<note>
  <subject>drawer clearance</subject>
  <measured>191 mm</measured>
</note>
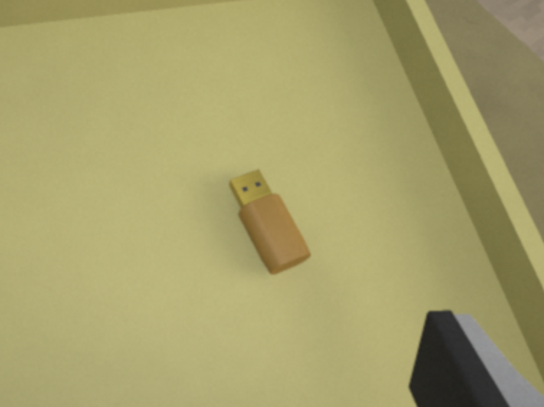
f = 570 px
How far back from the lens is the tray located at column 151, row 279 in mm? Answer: The z-distance from the camera to the tray located at column 151, row 279 is 192 mm.
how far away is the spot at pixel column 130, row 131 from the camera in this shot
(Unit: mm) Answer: The spot at pixel column 130, row 131 has a depth from the camera of 217 mm.
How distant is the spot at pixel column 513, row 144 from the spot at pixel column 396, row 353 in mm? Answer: The segment joining the spot at pixel column 396, row 353 and the spot at pixel column 513, row 144 has a length of 109 mm.
